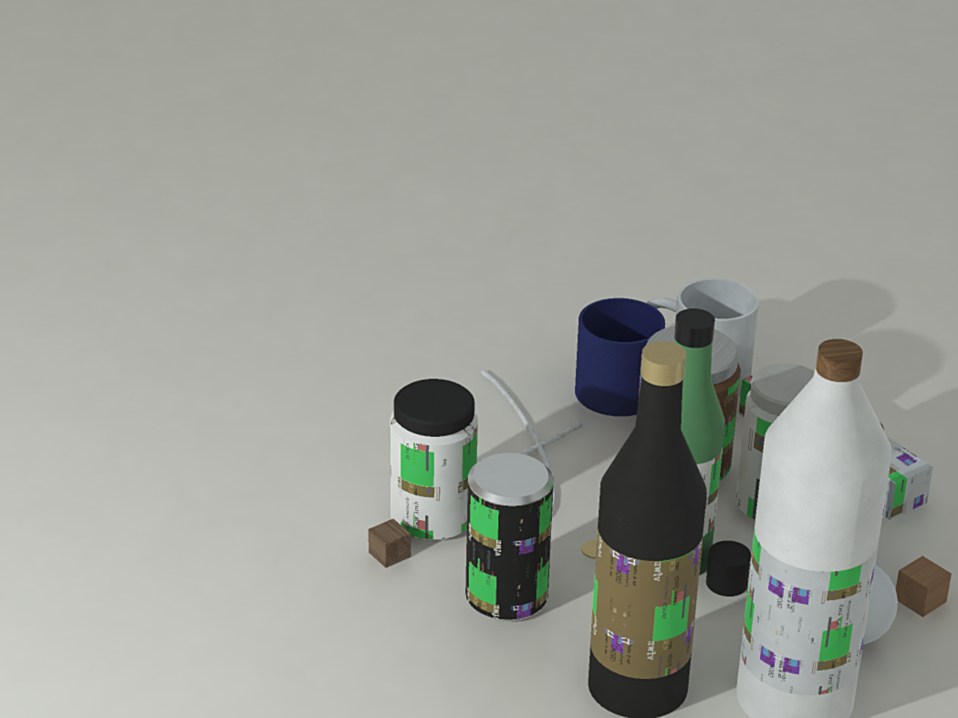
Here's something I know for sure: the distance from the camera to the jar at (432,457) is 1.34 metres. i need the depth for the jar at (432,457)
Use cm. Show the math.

Distance from the camera = 134.0 cm (given)
There's nothing to calculate: the depth is 134.0 cm.
